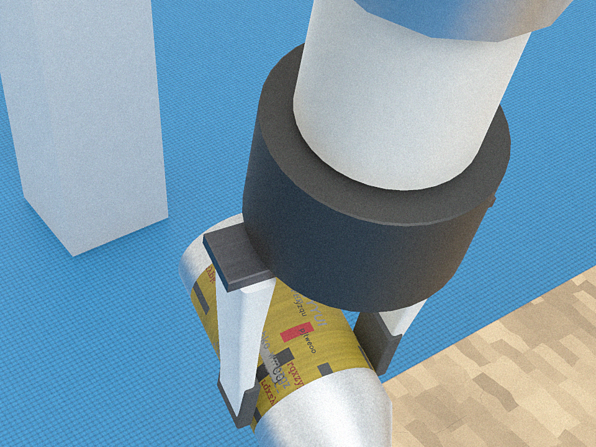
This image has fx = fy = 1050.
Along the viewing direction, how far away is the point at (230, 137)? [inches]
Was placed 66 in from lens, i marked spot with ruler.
66 in.

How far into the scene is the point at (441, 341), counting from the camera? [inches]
53 in.

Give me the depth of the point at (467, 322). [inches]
54 in.

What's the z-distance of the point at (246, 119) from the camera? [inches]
68 in.

